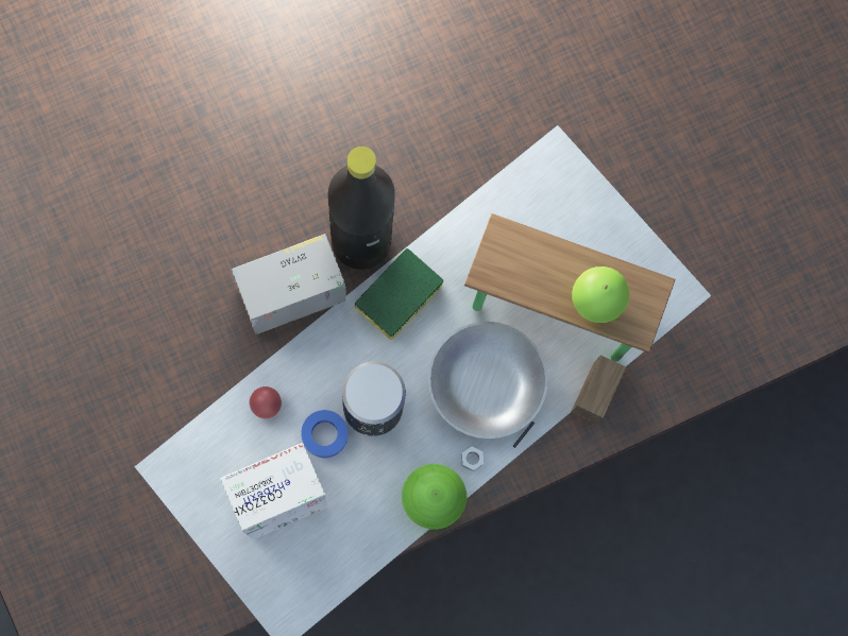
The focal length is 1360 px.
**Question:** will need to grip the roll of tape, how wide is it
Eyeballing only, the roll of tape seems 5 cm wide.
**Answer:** 6 cm

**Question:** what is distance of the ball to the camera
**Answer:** 166 cm

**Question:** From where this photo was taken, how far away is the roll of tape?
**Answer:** 167 cm

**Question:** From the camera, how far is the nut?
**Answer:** 167 cm

